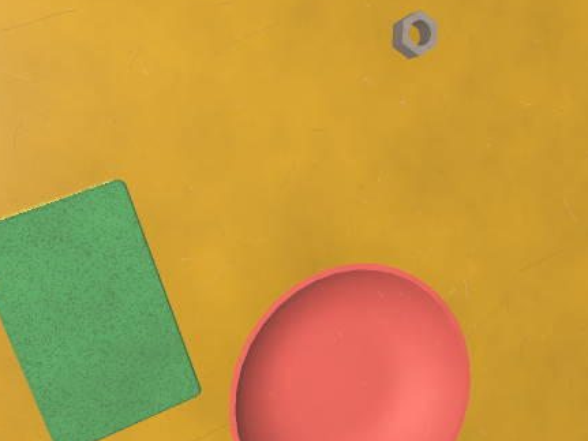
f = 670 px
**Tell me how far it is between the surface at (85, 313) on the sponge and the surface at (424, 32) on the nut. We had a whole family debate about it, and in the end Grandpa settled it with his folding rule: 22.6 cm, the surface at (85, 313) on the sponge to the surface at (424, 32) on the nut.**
22.6 cm

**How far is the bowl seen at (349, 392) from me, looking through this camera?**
36.6 cm

